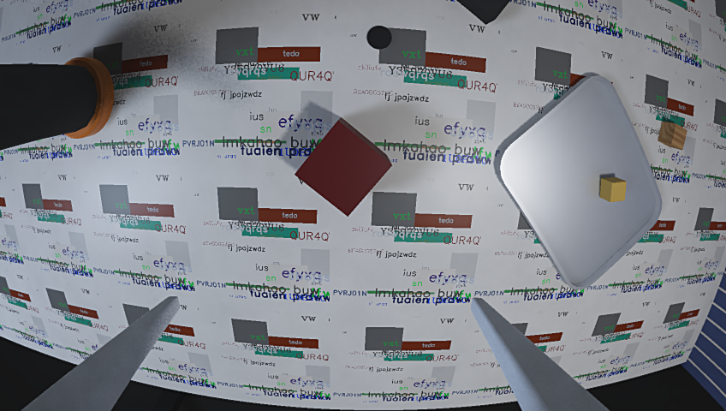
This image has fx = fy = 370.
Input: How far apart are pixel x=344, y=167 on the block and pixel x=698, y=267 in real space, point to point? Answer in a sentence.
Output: The distance from pixel x=344, y=167 on the block to pixel x=698, y=267 is 55.7 cm.
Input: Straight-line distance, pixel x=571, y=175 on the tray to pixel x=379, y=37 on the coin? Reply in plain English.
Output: Straight-line distance, pixel x=571, y=175 on the tray to pixel x=379, y=37 on the coin: 24.3 cm.
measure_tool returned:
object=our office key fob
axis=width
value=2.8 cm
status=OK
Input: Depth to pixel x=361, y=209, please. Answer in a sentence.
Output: Seen from the camera, pixel x=361, y=209 lies at a depth of 35.6 cm.
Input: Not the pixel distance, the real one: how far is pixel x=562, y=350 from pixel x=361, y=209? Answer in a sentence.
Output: From pixel x=562, y=350 to pixel x=361, y=209 it is 33.9 cm.
